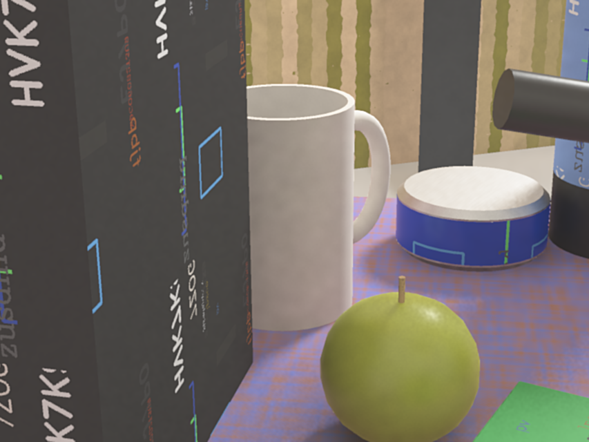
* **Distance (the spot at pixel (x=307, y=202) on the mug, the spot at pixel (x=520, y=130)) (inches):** 5.3
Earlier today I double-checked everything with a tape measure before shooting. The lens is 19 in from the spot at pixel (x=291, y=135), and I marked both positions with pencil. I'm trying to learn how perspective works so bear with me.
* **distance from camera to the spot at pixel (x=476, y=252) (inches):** 22.6
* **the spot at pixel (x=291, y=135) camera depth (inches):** 19
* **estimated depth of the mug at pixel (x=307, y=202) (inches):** 19.5
